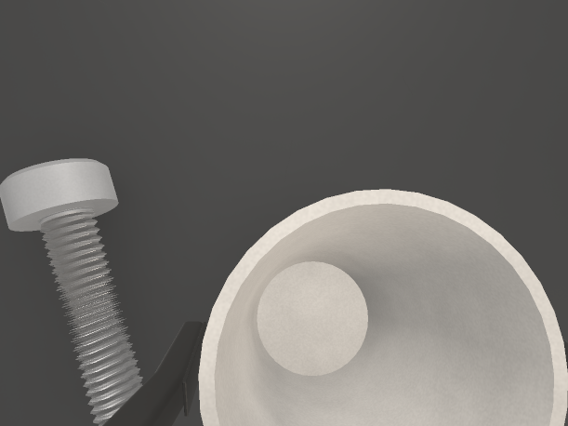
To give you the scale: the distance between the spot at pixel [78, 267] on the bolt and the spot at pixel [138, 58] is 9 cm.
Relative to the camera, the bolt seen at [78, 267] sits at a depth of 15 cm.
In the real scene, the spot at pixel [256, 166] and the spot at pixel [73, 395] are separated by 11 cm, point to point.
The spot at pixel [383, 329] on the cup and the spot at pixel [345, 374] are 2 cm apart.
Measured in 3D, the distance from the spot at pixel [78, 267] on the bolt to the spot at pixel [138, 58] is 9 cm.
